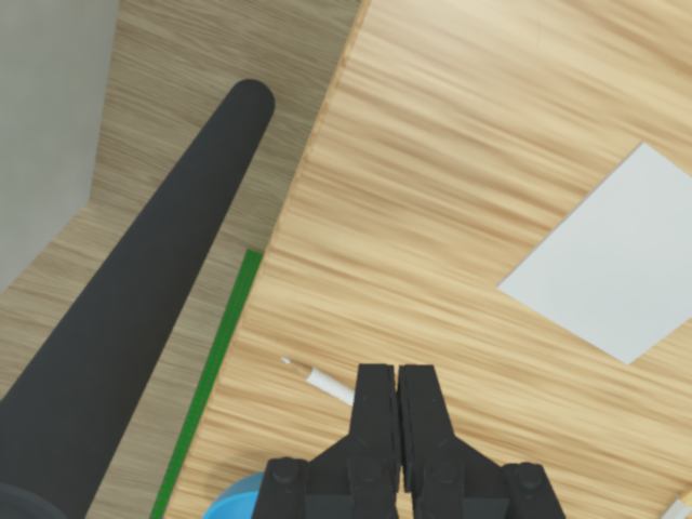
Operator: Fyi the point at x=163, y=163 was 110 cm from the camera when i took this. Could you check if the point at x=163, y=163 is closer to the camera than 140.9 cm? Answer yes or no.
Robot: yes
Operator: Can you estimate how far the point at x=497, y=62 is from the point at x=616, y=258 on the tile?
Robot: around 10 cm
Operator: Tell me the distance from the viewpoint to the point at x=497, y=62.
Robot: around 19.2 cm
